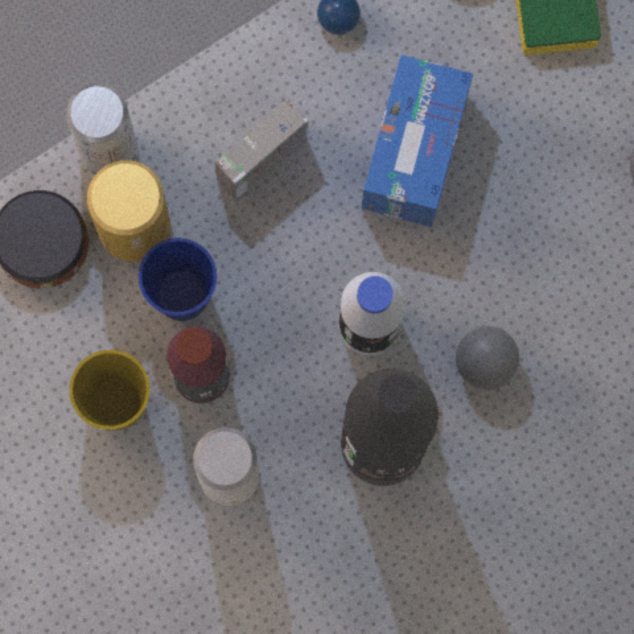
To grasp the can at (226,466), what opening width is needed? 0.05 m
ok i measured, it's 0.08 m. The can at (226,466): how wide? 0.08 m
